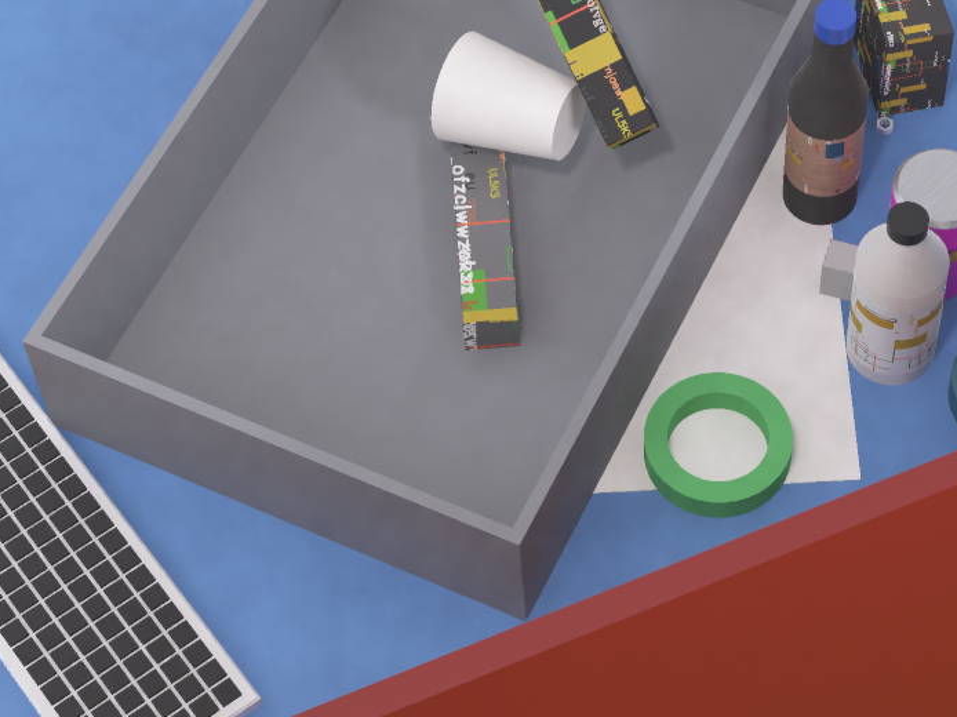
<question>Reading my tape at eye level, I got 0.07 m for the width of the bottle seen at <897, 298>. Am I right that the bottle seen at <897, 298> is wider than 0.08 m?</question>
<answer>No</answer>
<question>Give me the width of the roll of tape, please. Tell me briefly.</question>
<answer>The span of the roll of tape from edge to edge is 0.12 m.</answer>
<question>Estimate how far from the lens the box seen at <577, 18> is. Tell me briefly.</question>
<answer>The camera sees the box seen at <577, 18> at a depth of 2.21 m.</answer>
